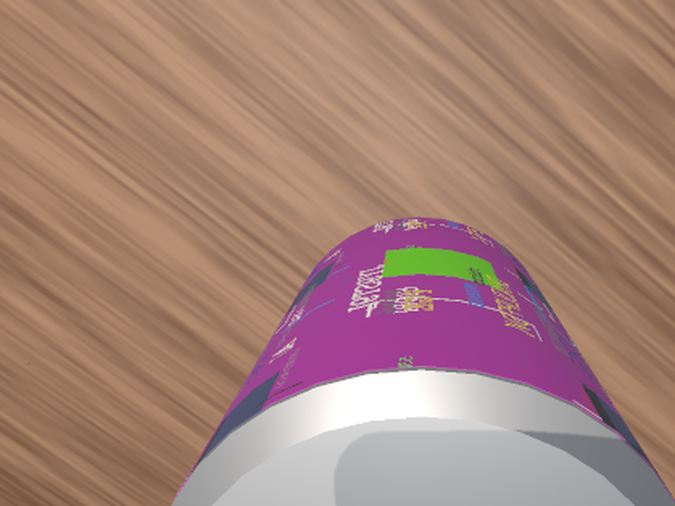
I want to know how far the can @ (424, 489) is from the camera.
7.4 cm

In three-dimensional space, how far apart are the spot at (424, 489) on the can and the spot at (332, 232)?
11.3 cm

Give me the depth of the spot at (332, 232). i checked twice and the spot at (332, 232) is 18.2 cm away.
18.2 cm

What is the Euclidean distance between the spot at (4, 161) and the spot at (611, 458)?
17.7 cm

